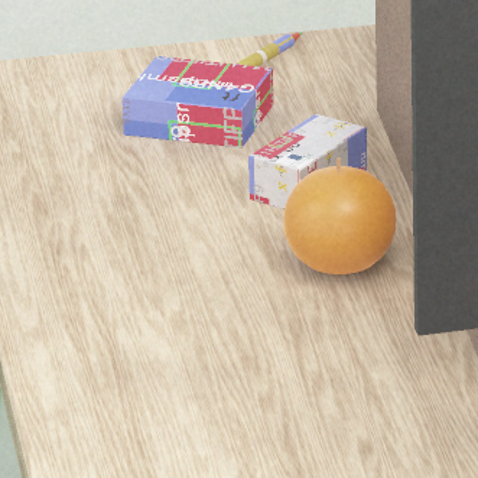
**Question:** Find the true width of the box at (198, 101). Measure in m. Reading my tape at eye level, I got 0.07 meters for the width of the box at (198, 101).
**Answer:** 0.07

